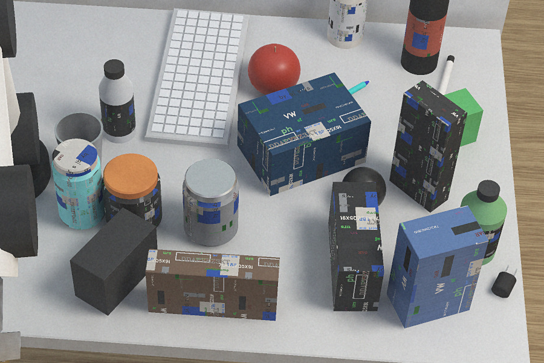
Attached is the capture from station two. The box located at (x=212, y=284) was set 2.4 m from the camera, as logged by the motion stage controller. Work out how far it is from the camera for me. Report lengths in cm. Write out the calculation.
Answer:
Distance from the camera = 240.0 cm (as stated)
There's nothing to calculate: the depth is 240.0 cm.
